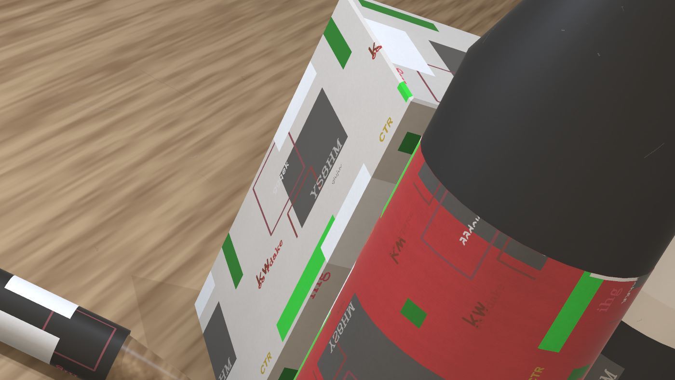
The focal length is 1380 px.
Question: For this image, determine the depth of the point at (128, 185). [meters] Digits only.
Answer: 0.485

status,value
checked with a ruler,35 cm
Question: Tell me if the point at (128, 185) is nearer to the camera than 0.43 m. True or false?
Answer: True

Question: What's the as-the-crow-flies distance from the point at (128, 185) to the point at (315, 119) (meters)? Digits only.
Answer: 0.087

